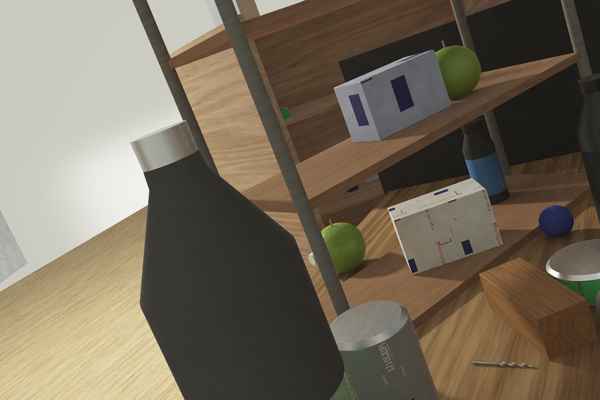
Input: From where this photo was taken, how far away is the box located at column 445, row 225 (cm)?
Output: 75
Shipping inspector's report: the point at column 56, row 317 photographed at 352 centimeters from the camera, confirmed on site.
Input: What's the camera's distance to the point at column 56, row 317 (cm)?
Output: 352
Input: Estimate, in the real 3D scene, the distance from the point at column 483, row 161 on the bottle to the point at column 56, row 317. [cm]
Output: 322
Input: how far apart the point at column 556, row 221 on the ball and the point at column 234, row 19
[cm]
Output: 45
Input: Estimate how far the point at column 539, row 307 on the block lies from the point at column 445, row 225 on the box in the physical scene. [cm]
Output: 23
